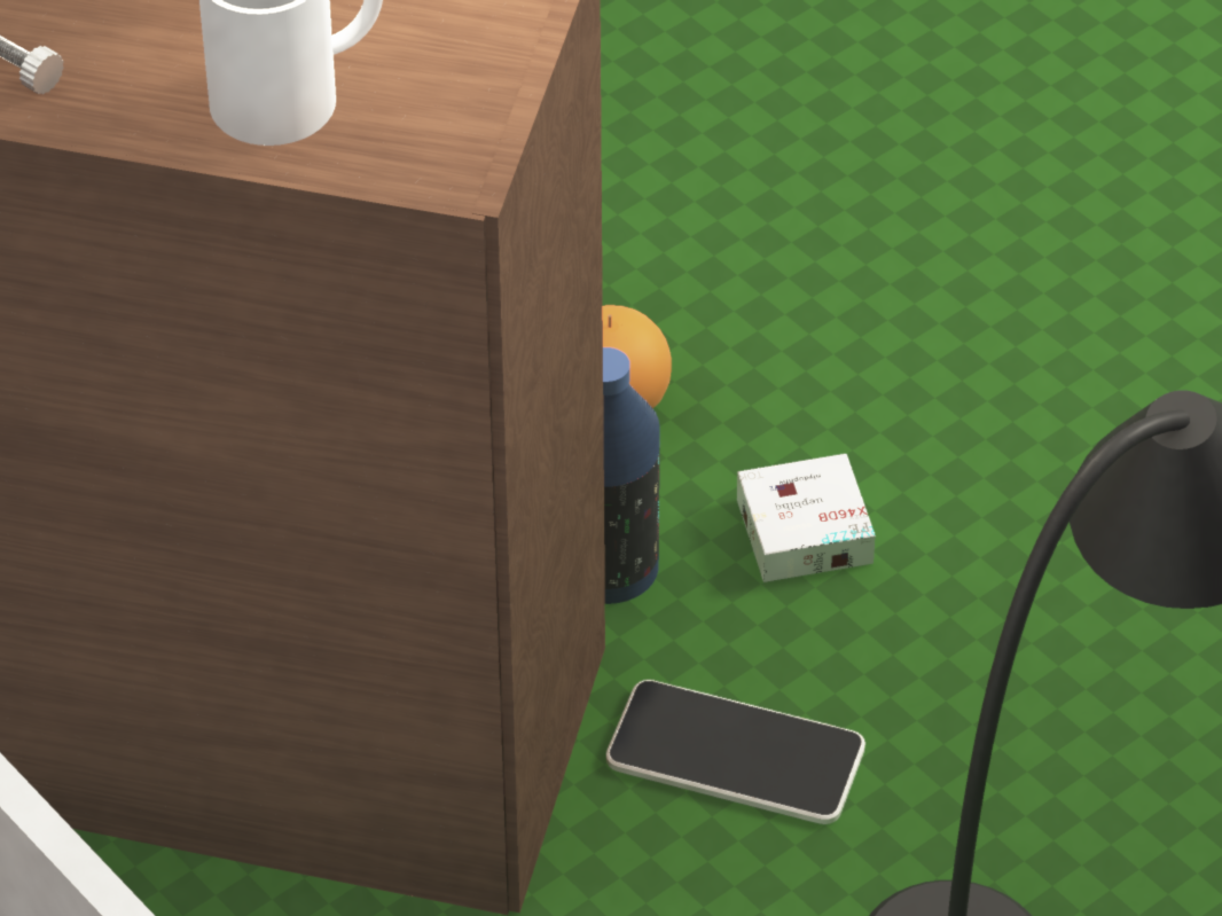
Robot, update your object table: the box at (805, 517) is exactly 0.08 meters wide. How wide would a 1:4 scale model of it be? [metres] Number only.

0.02

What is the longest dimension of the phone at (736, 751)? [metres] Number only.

0.15

